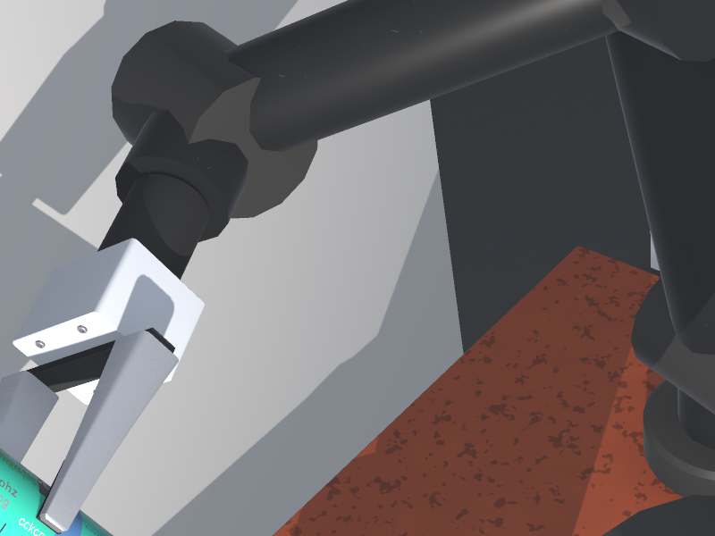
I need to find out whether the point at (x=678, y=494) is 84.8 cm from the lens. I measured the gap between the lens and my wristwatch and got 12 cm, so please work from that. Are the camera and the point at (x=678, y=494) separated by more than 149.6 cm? no
